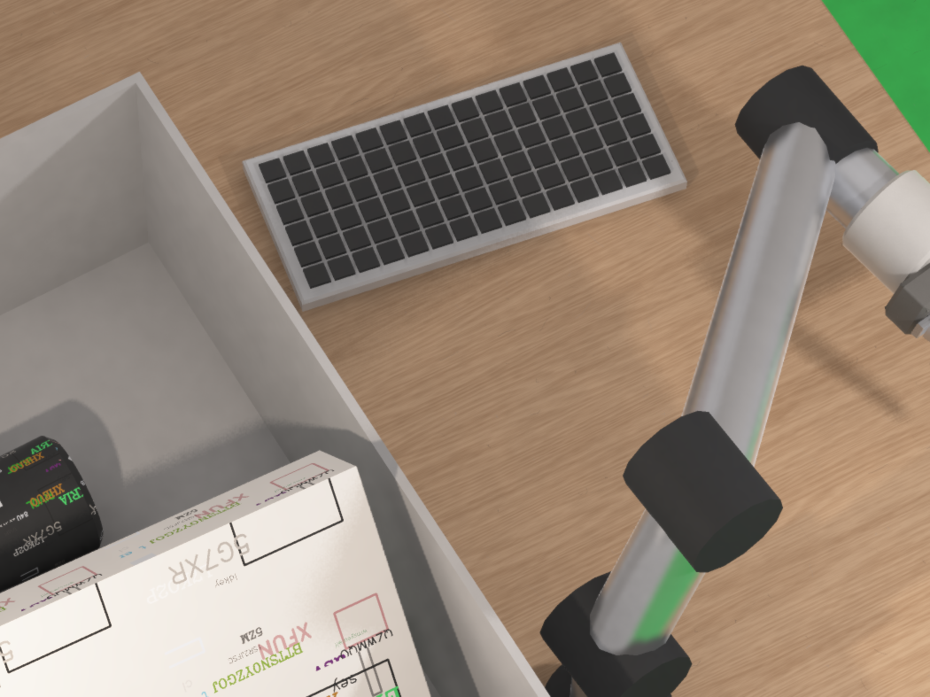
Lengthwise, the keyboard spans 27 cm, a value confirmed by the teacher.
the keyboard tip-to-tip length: 27 cm
